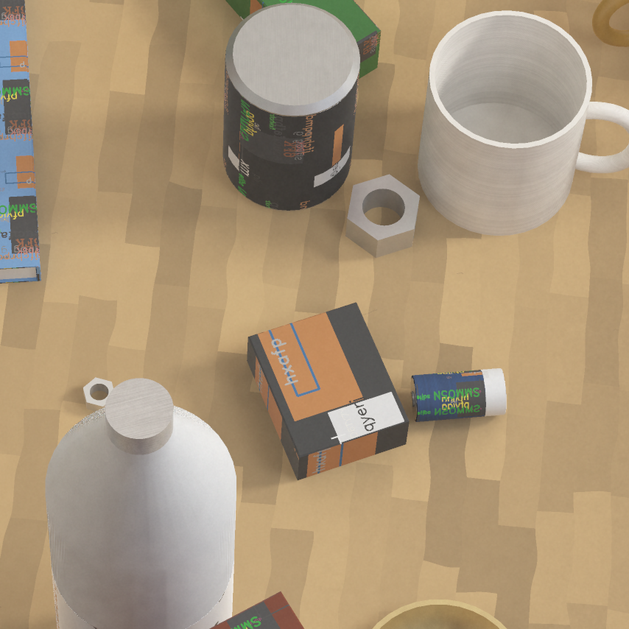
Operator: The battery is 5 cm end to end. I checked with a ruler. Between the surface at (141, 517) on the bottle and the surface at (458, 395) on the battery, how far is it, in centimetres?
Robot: 32 cm
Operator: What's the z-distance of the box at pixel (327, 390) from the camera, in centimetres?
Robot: 160 cm
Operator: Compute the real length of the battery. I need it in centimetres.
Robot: 5 cm
